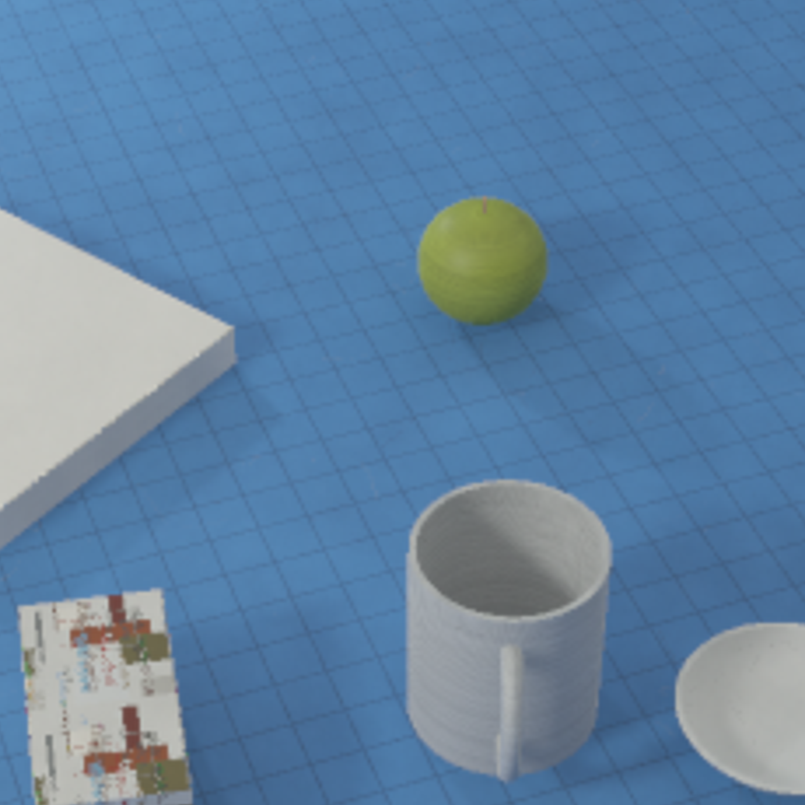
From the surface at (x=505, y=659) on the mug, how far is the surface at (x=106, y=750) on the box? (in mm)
177 millimeters
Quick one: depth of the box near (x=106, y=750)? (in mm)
1003 millimeters
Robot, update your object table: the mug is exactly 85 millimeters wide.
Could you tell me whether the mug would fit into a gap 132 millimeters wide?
yes
